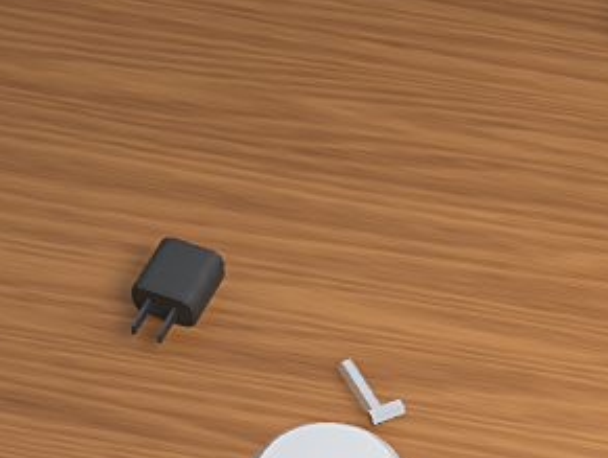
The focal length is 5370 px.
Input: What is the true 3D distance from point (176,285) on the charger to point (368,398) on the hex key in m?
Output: 0.1m
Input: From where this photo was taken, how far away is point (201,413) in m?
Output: 2.4m
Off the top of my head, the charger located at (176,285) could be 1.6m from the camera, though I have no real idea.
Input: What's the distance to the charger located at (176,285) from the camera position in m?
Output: 2.4m
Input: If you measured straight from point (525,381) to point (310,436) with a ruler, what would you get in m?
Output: 0.2m
